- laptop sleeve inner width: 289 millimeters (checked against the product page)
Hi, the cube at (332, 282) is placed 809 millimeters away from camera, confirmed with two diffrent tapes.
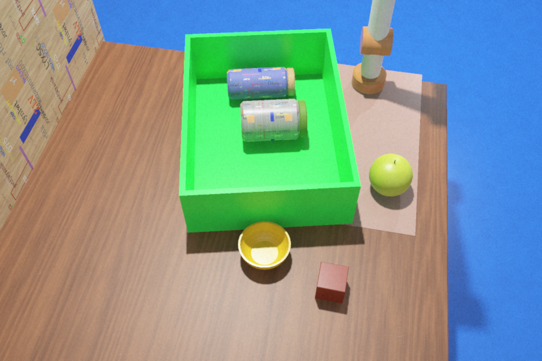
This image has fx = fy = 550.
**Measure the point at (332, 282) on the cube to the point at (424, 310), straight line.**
149 millimeters.

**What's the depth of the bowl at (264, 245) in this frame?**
889 millimeters.

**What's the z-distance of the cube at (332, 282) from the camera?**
809 millimeters.

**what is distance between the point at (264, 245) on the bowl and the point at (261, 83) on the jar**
323 millimeters.

